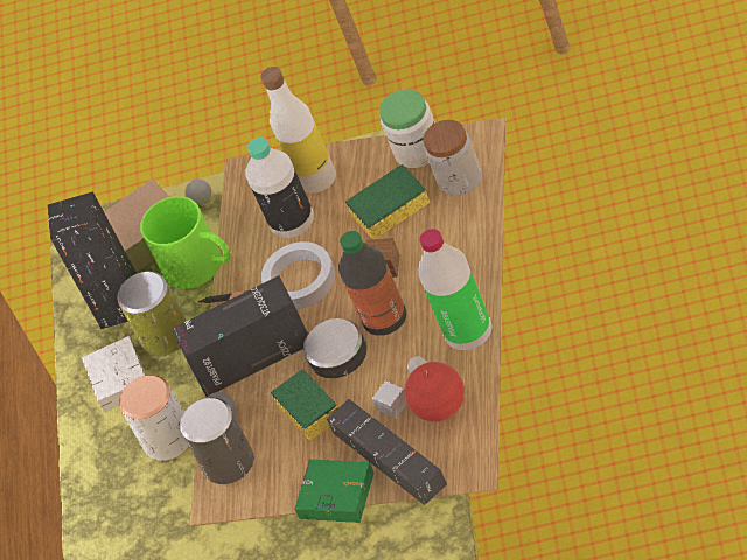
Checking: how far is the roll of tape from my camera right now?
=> 4.28 m.
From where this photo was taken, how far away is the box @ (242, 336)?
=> 4.12 m.
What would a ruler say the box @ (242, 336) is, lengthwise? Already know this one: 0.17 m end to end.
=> 0.17 m.
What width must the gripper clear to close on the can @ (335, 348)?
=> 0.08 m.
